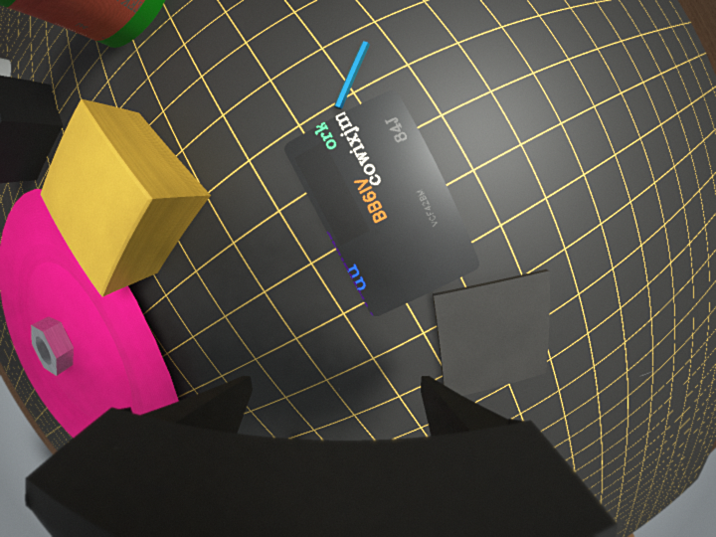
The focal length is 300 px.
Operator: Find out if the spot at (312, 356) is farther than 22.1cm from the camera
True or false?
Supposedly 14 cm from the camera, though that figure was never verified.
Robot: false
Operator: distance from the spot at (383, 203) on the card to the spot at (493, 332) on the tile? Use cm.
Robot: 7.9cm
